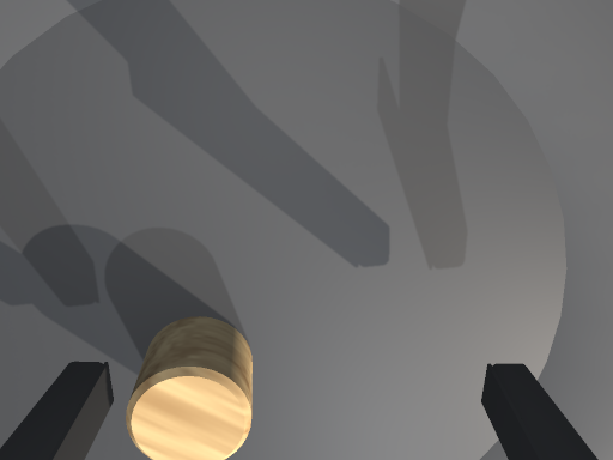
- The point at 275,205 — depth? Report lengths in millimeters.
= 110
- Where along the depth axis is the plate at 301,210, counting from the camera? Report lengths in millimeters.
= 111
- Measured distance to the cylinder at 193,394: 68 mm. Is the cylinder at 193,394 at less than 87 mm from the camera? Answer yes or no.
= Yes.
